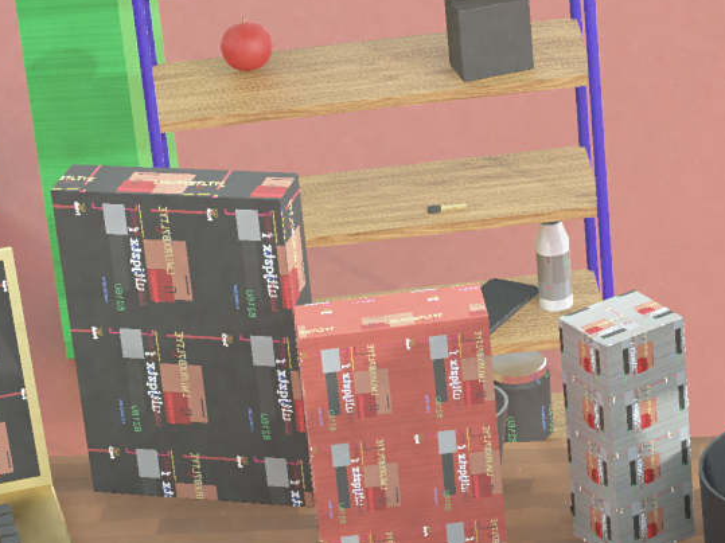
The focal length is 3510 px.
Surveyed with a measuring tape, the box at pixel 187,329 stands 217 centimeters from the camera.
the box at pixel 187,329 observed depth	217 centimeters
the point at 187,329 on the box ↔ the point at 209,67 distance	115 centimeters
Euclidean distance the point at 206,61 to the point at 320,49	11 centimeters
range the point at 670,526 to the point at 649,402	9 centimeters
